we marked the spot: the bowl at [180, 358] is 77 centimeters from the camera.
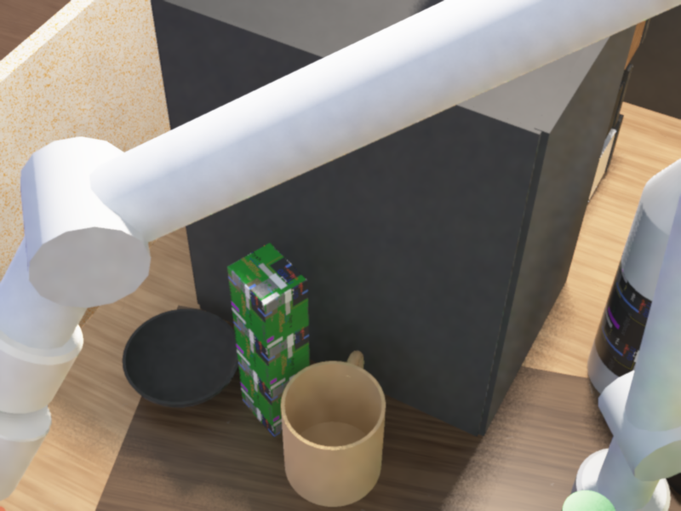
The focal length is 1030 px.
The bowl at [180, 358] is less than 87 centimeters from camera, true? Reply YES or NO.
YES.
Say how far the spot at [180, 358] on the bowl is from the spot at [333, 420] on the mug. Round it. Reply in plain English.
I get 13 centimeters.
